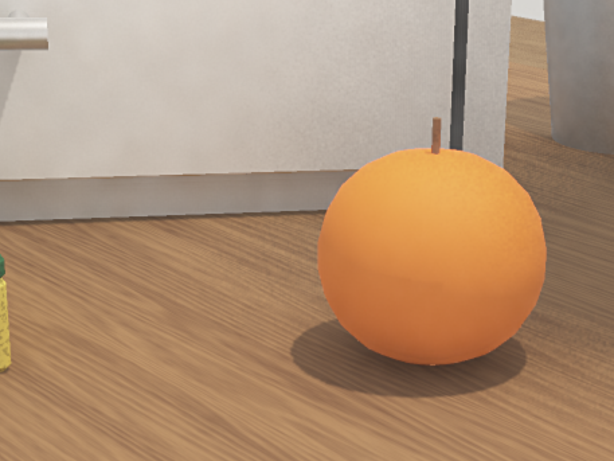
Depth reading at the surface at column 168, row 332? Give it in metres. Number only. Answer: 0.441
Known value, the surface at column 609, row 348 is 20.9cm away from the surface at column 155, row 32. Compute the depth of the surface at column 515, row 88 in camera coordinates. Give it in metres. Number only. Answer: 0.824
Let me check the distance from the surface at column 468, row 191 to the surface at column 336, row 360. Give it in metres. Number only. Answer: 0.067
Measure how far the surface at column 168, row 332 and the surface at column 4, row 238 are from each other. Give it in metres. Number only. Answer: 0.118
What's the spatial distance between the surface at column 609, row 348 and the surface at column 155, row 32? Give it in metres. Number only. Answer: 0.209
